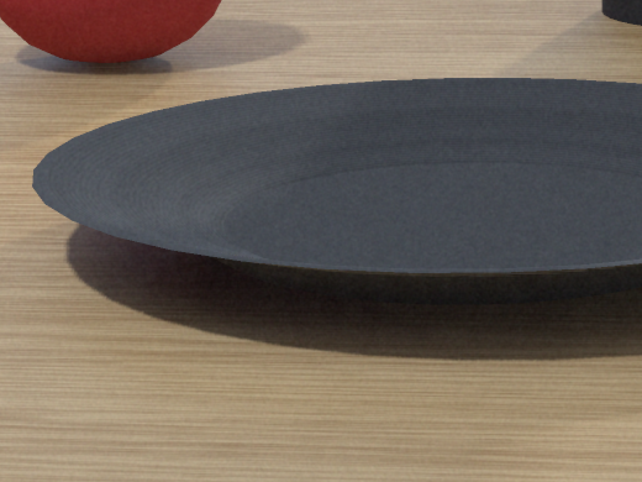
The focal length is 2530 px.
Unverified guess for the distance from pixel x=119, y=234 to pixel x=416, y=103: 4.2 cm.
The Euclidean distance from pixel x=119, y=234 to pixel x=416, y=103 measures 16.4 cm.
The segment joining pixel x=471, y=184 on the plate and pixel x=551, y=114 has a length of 5 cm.
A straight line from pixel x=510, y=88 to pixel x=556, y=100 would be 1.5 cm long.
